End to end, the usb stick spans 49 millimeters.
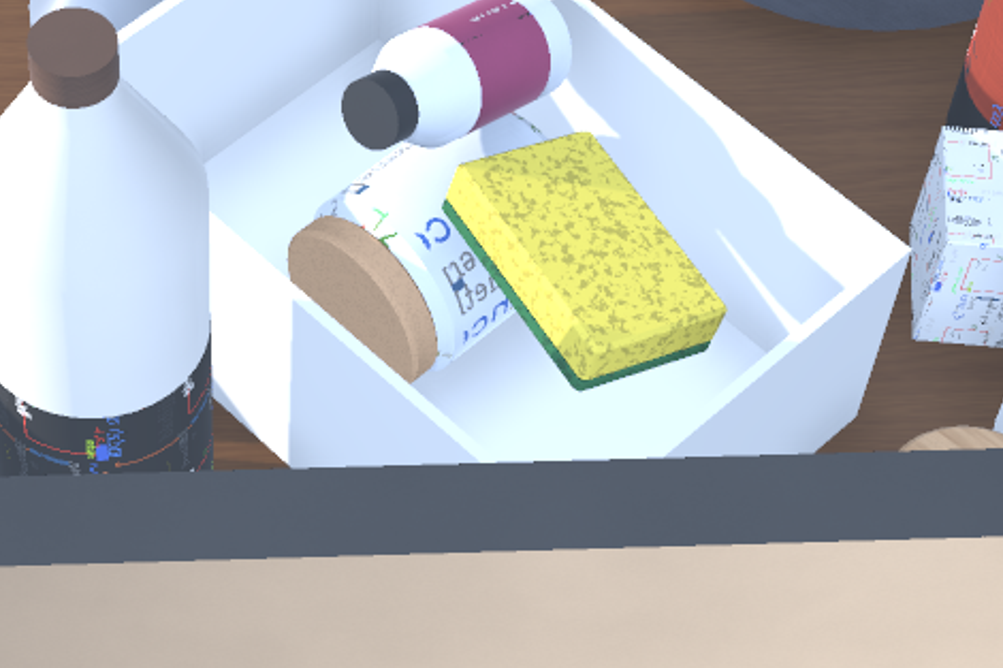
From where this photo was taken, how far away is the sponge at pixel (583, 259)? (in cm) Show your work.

True size ≈ 11.0 cm
Edges: (506, 152), (661, 364)
Size in the image = sqrt((661 - 506)^2 + (364 - 152)^2) = 263 px
Focal length ≈ 2820 px
Distance = focal length * true size / size in the image = 2820 * 11.0 / 263 = 117.9 cm
